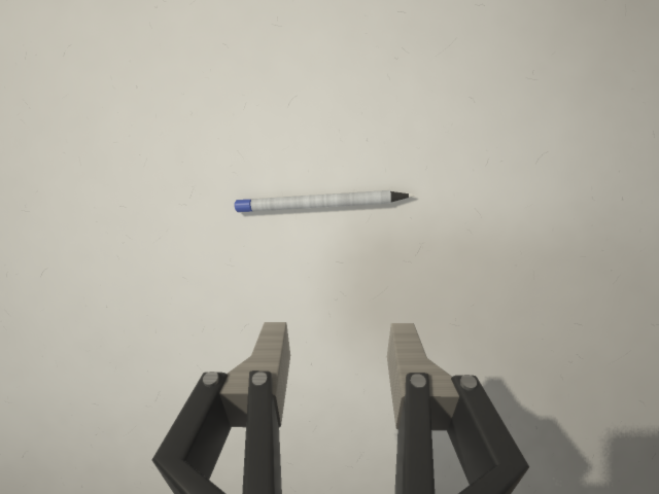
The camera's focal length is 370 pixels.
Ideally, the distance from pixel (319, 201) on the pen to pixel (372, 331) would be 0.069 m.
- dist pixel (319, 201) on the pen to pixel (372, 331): 0.095 m
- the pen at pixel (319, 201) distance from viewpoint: 0.232 m
